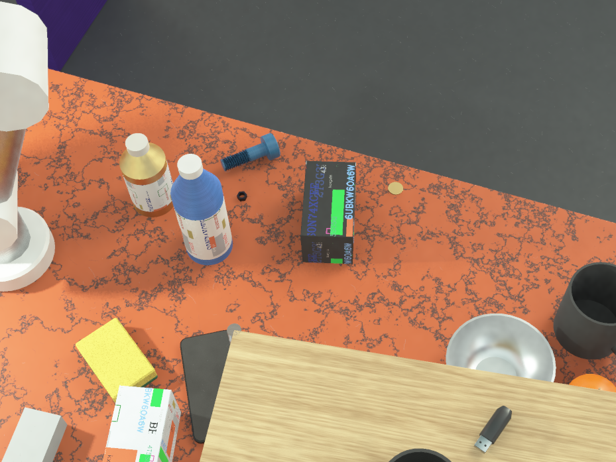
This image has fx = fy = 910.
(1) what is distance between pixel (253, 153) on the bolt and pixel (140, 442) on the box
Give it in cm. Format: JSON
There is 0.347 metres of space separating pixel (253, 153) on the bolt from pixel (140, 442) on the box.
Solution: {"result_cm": 34.7}
